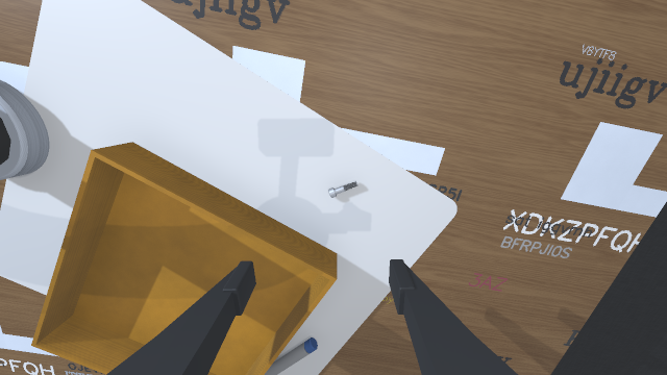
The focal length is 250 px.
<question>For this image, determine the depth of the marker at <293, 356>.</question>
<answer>Estimated at 11.8 inches.</answer>
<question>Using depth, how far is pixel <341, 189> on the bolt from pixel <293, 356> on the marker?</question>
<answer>It's about 8.6 inches.</answer>
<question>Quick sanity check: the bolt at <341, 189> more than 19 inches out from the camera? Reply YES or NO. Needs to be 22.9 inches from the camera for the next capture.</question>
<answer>NO.</answer>
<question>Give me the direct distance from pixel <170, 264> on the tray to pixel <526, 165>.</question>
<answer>I get 14.7 inches.</answer>
